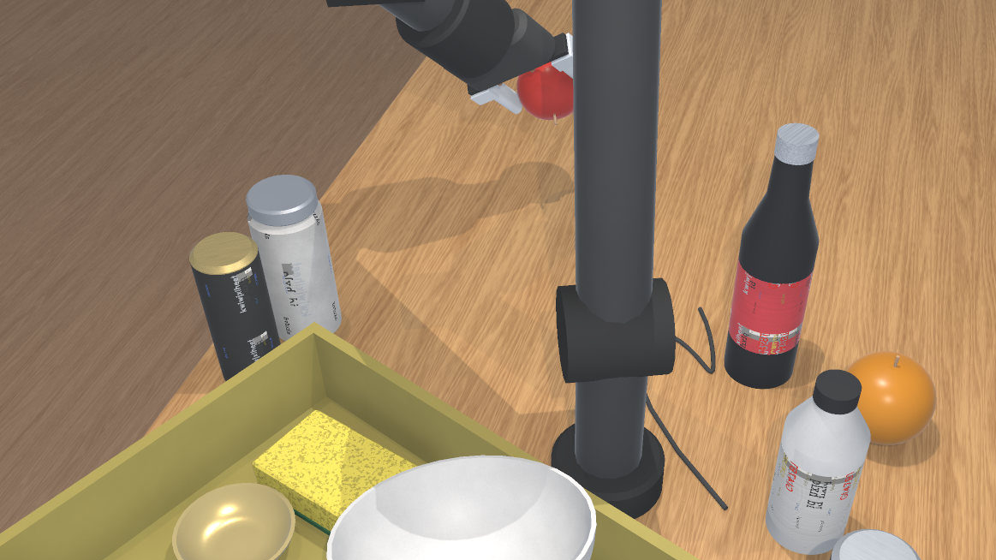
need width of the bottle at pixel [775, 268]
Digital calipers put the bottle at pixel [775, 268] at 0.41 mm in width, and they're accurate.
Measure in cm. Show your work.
0.41 mm can't be right, so I'll go by the picture.
Distance ~ 85.1 cm
Edge pixels: (739, 248), (814, 263)
Span in pixels = sqrt((814 - 739)**2 + (263 - 248)**2) = 76 px
Focal length ~ 1090 px
Real span = distance * span in pixels / focal length = 85.1 * 76 / 1090 = 5.9 cm
